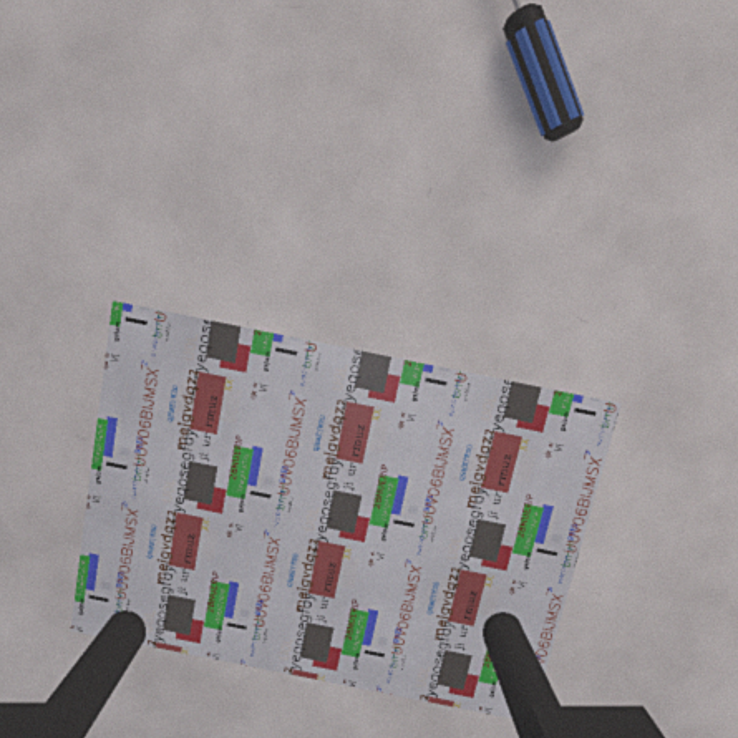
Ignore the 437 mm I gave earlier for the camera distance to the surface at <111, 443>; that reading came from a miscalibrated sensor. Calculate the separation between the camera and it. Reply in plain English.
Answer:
I'd estimate 357 mm.
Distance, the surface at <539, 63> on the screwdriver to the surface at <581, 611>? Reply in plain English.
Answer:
roughly 308 mm
